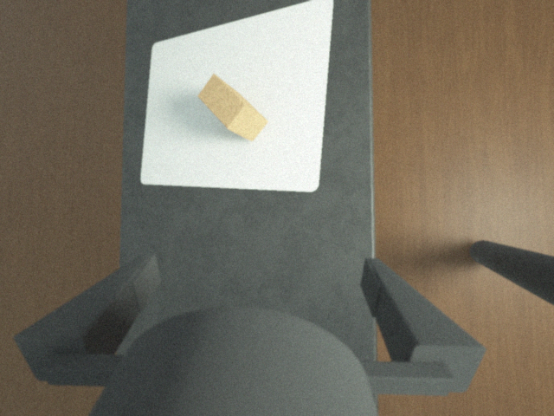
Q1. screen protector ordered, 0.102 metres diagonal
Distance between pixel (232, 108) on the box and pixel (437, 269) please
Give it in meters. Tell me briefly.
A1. Around 1.054 metres.

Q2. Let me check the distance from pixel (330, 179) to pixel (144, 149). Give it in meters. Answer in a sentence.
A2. I get 0.401 metres.

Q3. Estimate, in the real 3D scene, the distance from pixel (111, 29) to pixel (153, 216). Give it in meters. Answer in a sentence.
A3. It comes to 2.264 metres.

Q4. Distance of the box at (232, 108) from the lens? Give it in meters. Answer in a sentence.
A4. The box at (232, 108) sits about 0.386 metres away.

